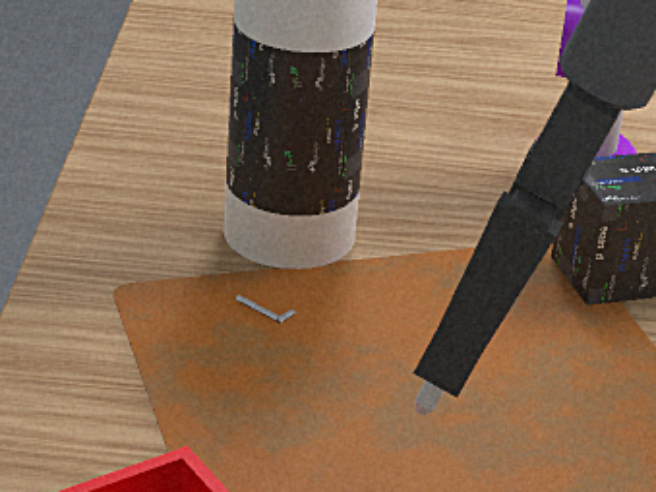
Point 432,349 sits 81.8cm from the camera.
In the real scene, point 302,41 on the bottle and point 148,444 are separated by 25.9cm, point to point.
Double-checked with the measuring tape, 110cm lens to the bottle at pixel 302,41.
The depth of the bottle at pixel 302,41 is 110cm.
